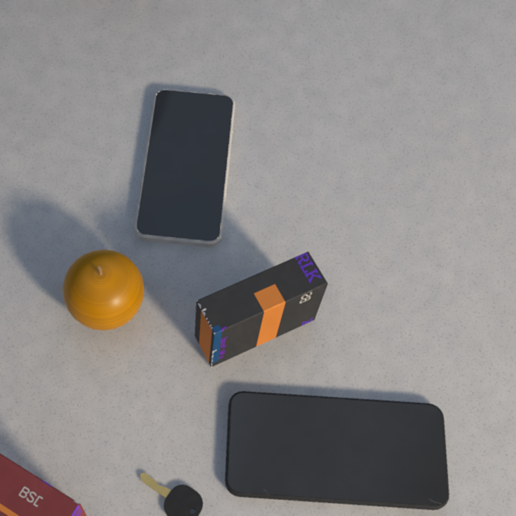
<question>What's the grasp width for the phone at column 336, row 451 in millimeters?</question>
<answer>75</answer>
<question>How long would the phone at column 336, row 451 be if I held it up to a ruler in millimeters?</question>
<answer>154</answer>
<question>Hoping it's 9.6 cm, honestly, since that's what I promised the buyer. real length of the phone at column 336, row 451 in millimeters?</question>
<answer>154</answer>
